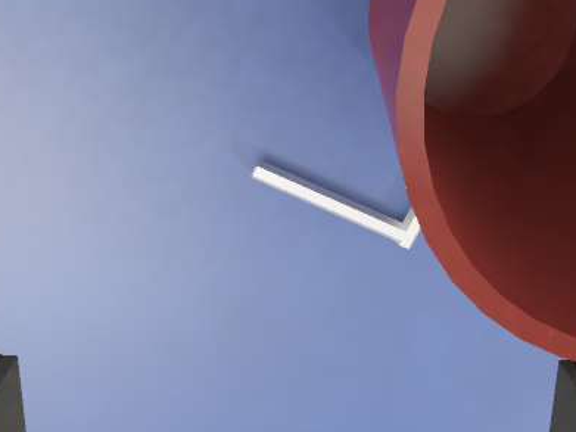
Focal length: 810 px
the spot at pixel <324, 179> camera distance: 184 millimeters
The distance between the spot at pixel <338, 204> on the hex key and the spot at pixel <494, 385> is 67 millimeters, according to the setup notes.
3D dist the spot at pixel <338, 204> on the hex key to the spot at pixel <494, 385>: 67 millimeters
